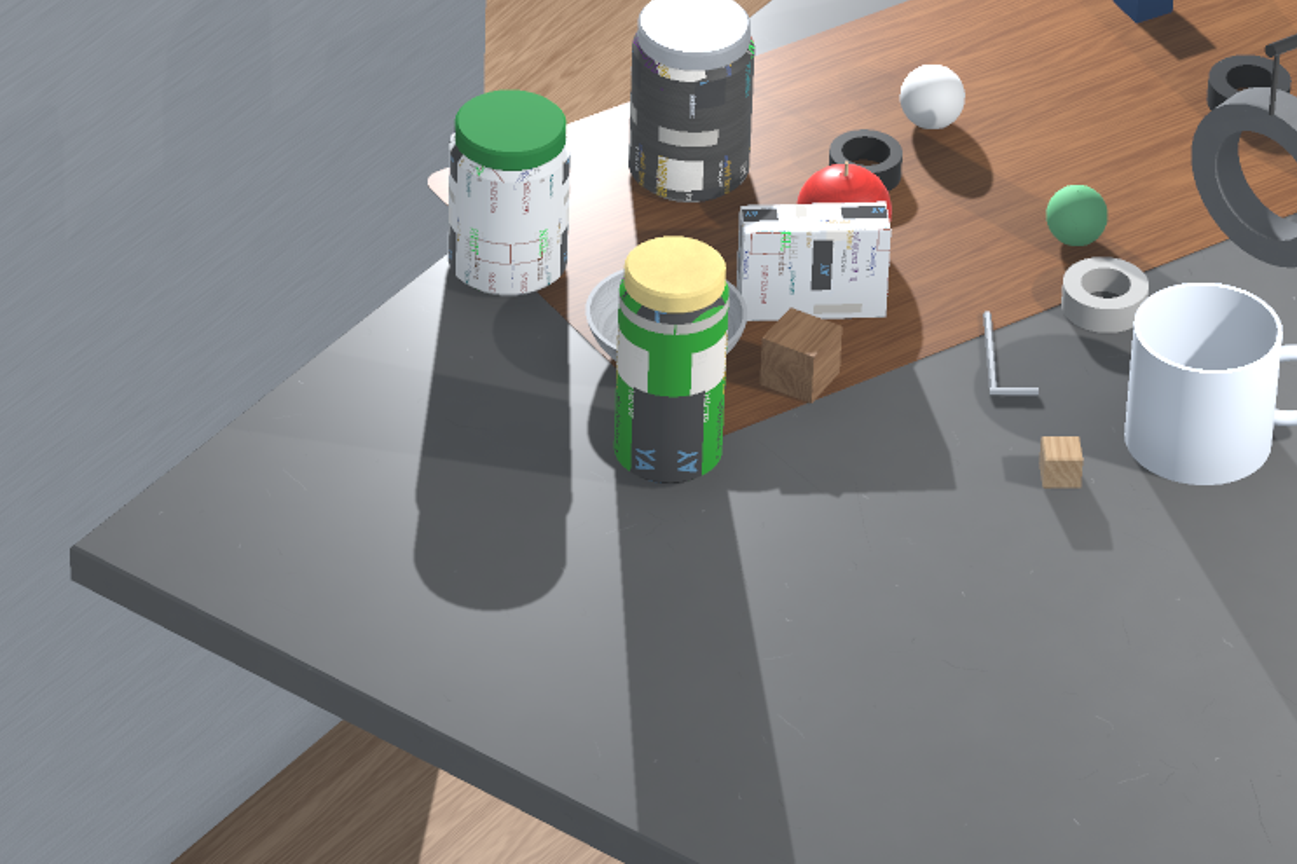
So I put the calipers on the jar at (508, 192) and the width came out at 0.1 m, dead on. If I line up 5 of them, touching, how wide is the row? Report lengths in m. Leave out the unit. 0.5
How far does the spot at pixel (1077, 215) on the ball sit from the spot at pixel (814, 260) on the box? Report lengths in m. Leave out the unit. 0.25
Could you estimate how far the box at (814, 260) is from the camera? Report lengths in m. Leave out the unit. 6.4
